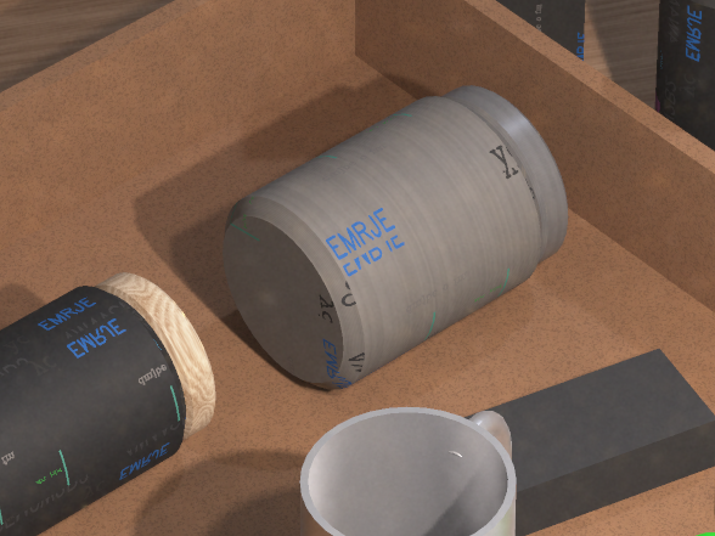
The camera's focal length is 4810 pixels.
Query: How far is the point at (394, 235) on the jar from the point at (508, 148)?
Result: About 0.07 m.
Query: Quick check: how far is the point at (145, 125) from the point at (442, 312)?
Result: That's roughly 0.18 m.
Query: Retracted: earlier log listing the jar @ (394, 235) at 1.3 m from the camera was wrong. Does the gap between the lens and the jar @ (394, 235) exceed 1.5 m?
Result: yes
